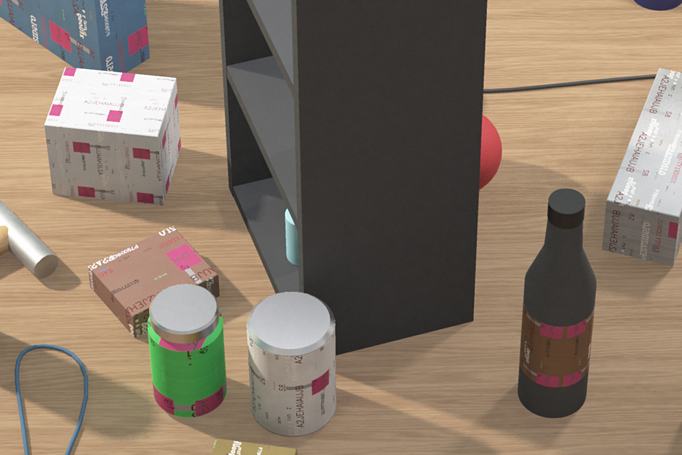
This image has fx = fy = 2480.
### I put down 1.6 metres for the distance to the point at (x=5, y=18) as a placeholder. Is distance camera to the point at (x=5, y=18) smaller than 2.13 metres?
No.

